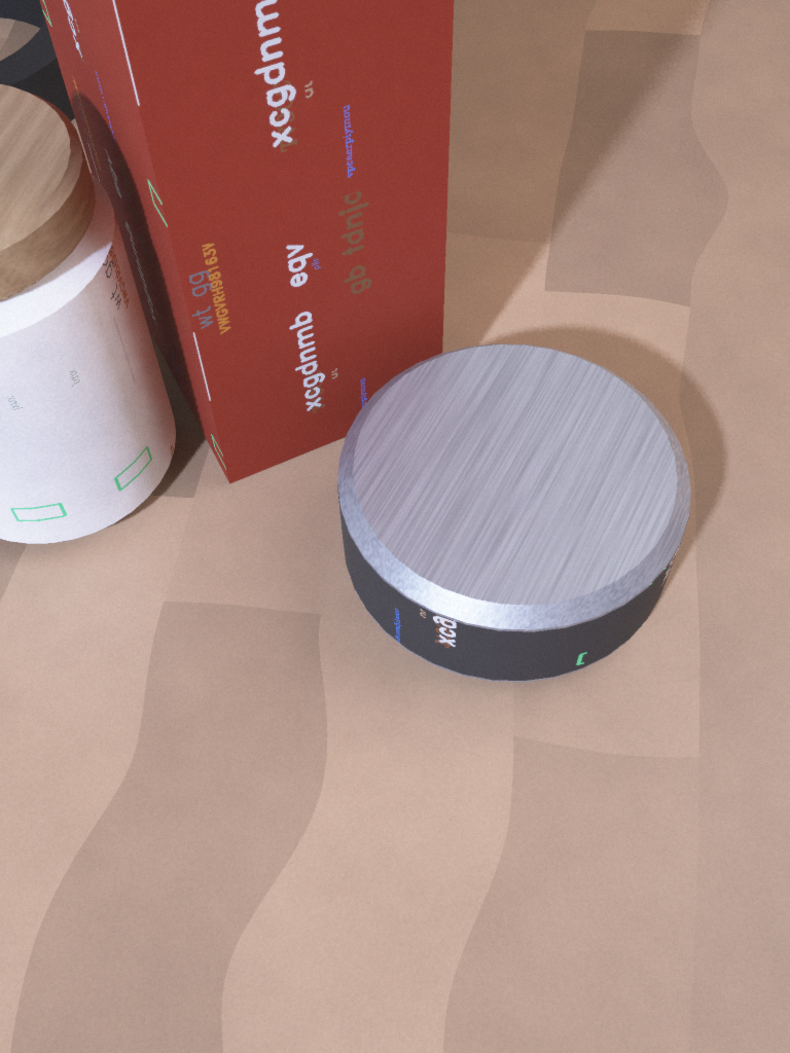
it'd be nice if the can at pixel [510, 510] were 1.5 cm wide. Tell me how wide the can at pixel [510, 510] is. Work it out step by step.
Depth ≈ 25.8 cm
Edge pixels: (340, 455), (671, 566)
Span in the image = √((671 − 340)² + (566 − 455)²) = 349 px
Focal length ≈ 1090 px
Physical span = depth × span in the image ÷ focal length = 25.8 × 349 ÷ 1090 = 8.3 cm
